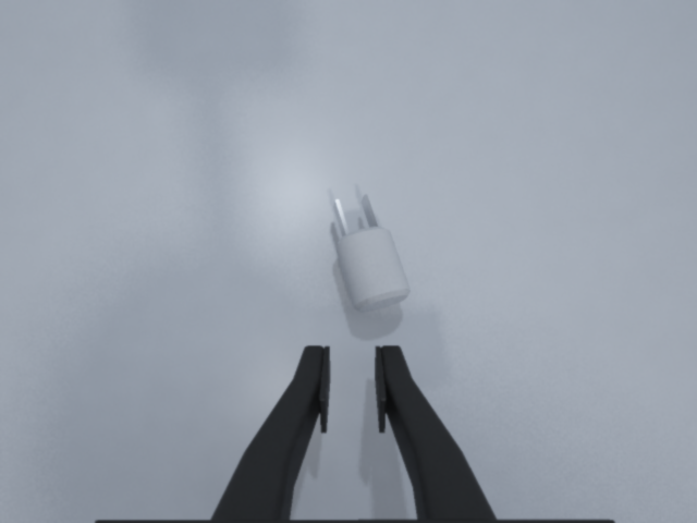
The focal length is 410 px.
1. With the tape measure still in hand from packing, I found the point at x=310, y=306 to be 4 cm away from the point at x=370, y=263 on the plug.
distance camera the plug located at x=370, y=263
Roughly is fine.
20 cm.
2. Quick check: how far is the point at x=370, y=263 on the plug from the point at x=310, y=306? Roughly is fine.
4 cm.
